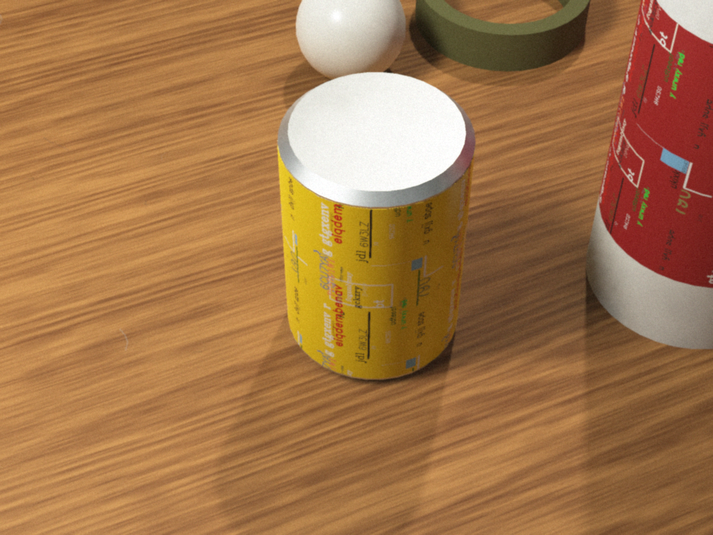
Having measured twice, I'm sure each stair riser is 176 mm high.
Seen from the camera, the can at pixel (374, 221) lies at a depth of 431 mm.
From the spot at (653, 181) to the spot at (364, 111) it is 115 mm.
